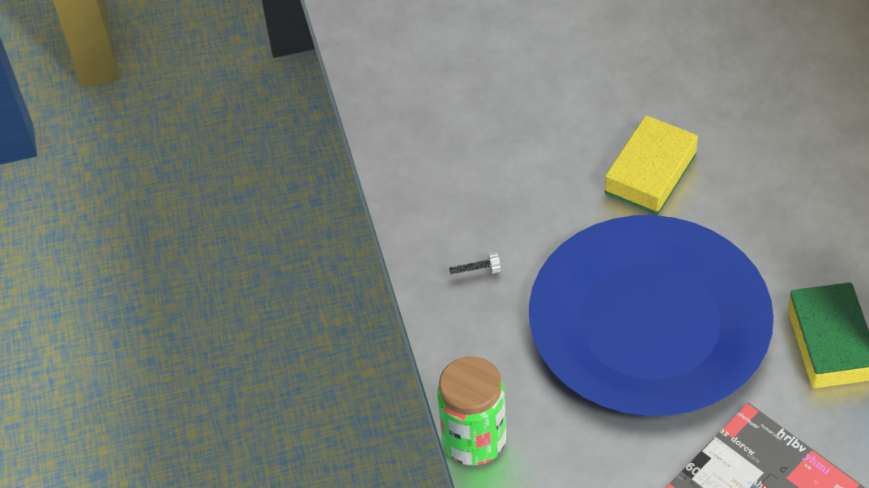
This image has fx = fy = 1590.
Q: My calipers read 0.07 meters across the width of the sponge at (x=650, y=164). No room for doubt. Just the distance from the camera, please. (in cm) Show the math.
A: True size = 7.0 cm (from the question)
Opposite edges: (624, 147), (678, 181)
Size in the image = sqrt((678 - 624)^2 + (181 - 147)^2) = 64 px
Distance = focal length * true size / size in the image = 1590 * 7.0 / 64 = 173.9 cm
